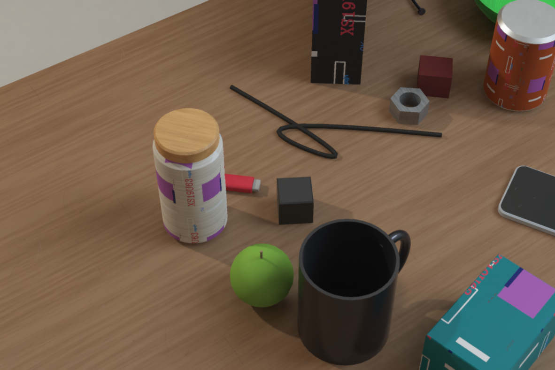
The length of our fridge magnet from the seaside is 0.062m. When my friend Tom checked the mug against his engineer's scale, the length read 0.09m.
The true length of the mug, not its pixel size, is 0.09m.
